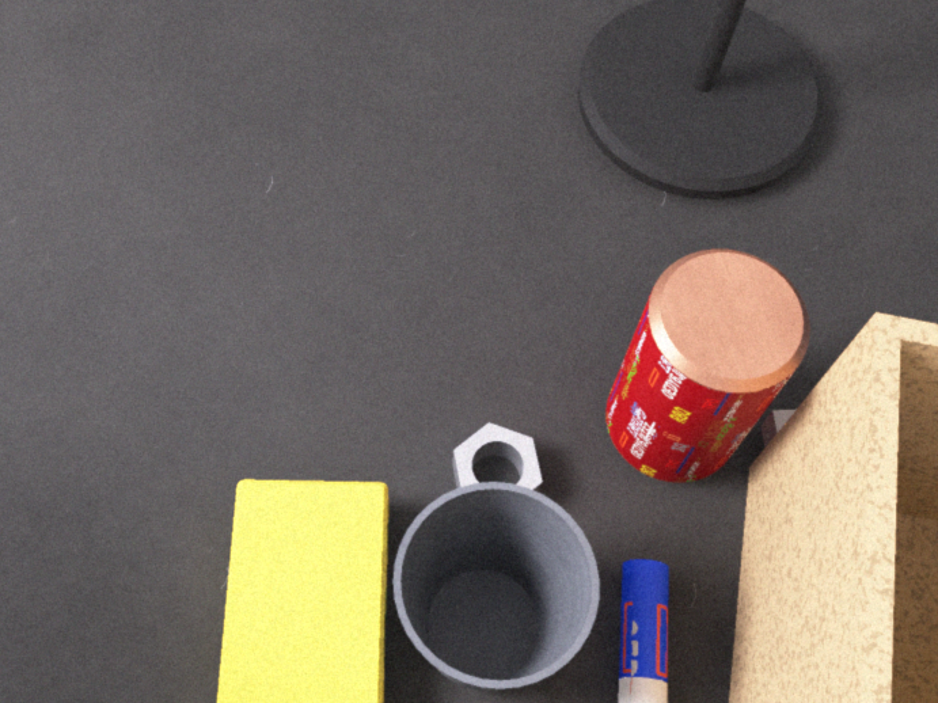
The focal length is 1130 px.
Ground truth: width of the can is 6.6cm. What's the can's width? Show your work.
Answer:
True size: about 6.6 cm (from the question)
So the width is 6.6 cm.
